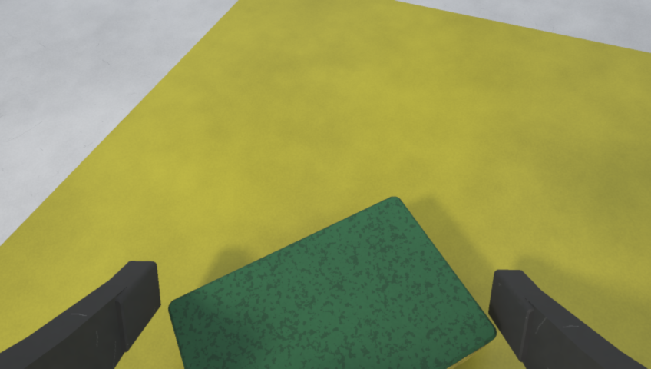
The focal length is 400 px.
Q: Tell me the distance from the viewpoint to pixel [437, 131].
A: roughly 20.5cm
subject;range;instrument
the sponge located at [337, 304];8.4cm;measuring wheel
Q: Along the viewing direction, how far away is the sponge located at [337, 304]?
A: 8.4cm
